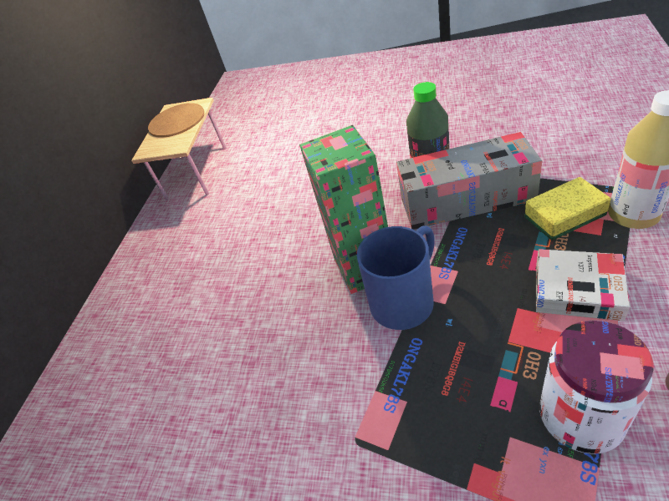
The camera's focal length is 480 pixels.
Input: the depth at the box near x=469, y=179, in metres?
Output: roughly 0.64 m
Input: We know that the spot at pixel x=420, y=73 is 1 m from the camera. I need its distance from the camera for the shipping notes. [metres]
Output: 1 m
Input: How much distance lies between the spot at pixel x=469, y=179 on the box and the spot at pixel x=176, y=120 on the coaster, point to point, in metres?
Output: roughly 0.52 m
